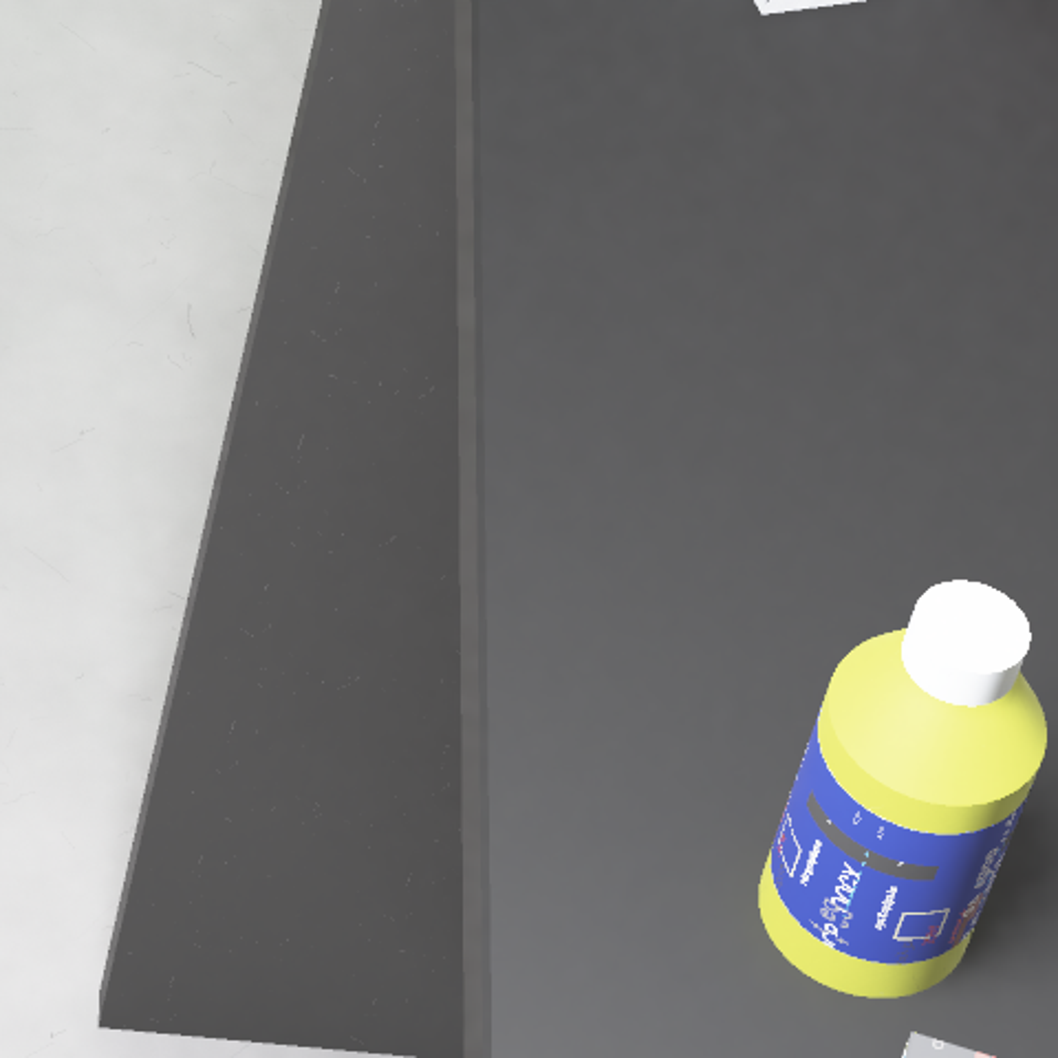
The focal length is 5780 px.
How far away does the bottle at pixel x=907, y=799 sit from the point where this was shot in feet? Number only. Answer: 4.8
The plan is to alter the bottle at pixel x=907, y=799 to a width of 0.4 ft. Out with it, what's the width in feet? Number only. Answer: 0.2
